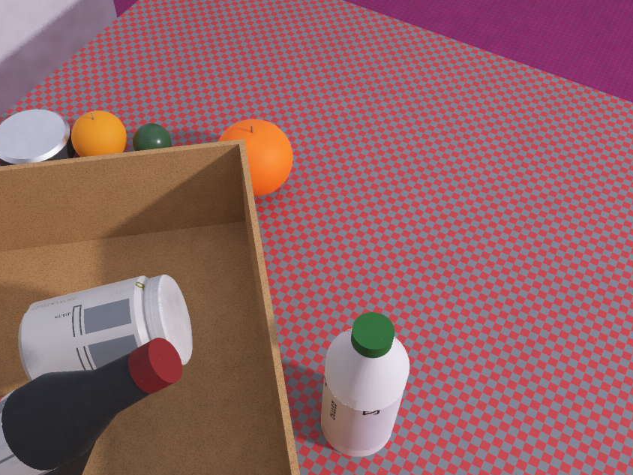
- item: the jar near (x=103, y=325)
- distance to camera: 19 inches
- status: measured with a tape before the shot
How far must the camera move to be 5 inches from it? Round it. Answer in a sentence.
Going by the figure you gave, it's 14 inches.
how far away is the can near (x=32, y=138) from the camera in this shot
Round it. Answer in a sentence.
The depth is 28 inches.
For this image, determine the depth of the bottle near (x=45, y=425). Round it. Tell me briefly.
Depth: 16 inches.
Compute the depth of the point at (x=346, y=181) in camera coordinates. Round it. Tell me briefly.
29 inches.
